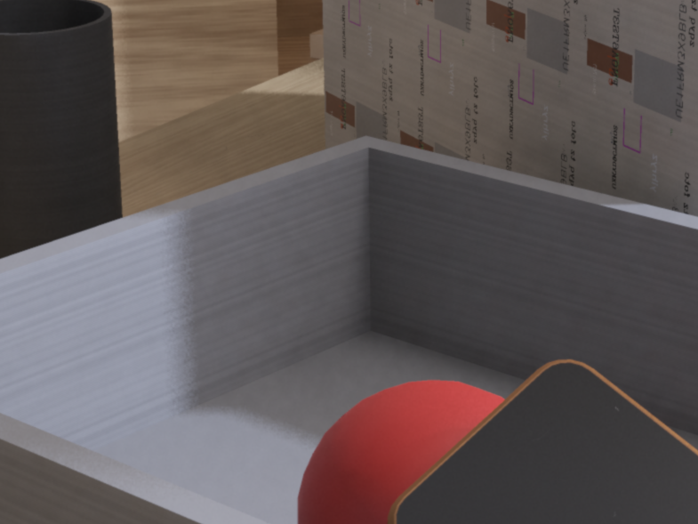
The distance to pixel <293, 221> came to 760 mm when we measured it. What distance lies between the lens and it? 760 mm
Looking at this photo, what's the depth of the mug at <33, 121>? Around 860 mm
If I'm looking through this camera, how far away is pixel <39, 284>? Around 677 mm
